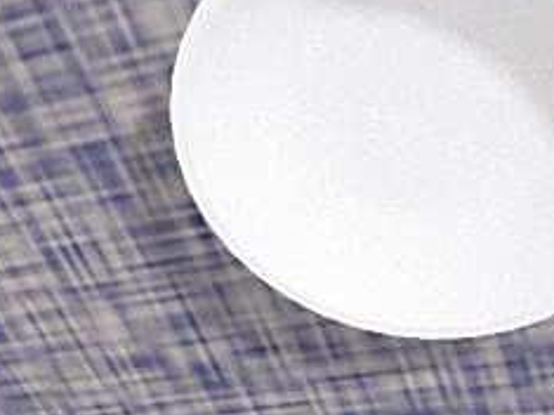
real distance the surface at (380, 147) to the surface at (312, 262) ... 3 centimetres.
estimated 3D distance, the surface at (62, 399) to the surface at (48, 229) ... 6 centimetres.
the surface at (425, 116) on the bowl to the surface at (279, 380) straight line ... 9.2 centimetres.
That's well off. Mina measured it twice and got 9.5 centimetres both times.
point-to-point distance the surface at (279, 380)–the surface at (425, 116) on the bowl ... 9.5 centimetres.
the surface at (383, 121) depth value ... 20.5 centimetres.
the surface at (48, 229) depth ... 24.9 centimetres.
